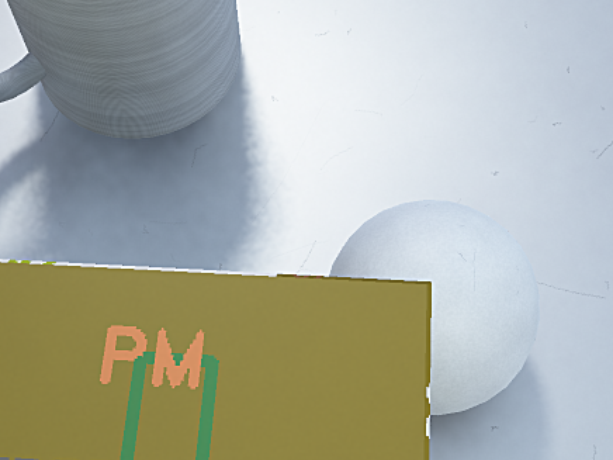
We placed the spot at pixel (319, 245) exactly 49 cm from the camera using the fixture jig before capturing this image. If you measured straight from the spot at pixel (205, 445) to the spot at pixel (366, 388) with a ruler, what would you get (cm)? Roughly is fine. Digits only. 3
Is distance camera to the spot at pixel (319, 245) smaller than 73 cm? yes
